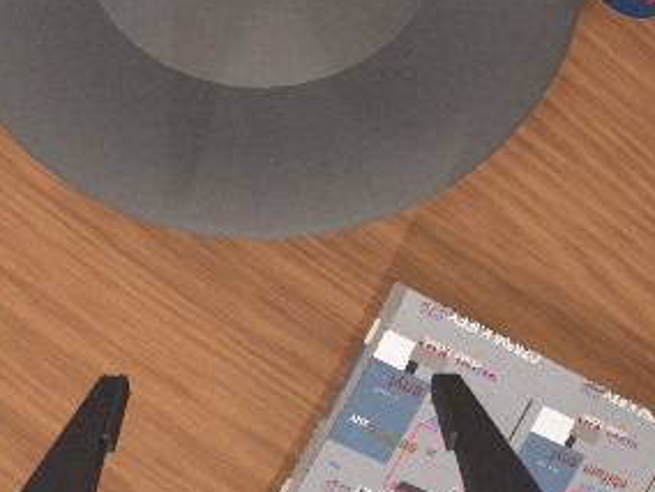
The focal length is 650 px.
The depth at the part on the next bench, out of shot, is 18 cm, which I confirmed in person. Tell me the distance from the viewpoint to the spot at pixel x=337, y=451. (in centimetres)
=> 18 cm.
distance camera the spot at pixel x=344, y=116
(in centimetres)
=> 18 cm.
